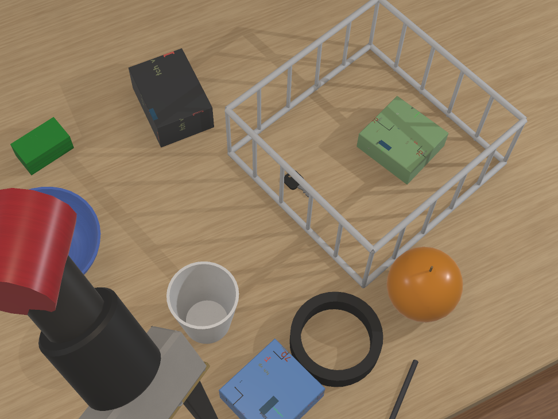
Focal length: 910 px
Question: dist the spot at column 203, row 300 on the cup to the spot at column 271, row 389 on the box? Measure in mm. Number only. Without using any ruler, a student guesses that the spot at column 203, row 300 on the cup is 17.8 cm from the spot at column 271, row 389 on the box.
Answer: 133

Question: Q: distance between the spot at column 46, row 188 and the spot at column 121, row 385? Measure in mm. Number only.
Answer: 388

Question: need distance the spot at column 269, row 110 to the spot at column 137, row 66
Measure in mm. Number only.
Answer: 168

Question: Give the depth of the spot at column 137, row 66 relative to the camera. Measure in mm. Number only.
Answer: 1084

